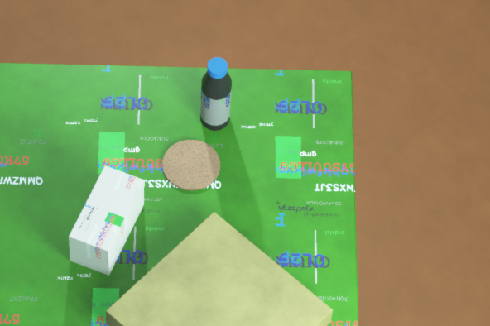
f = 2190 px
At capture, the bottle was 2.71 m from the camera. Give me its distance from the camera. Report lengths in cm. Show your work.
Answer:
Depth = 271.0 cm (as stated)
So the depth is 271.0 cm.
